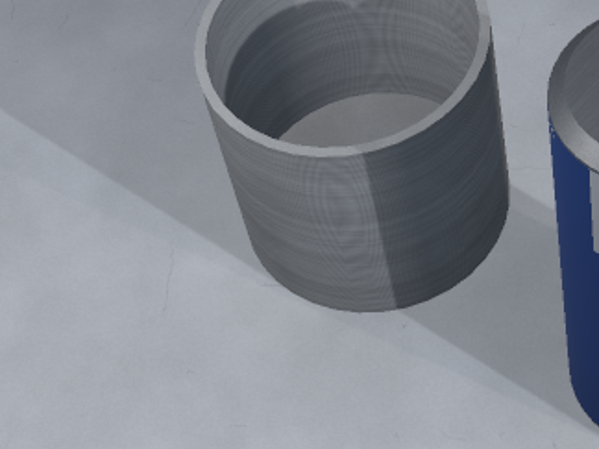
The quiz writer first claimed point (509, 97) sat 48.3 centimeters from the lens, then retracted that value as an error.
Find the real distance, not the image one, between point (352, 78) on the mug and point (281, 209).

8.2 centimeters

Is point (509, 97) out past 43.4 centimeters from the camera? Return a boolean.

true

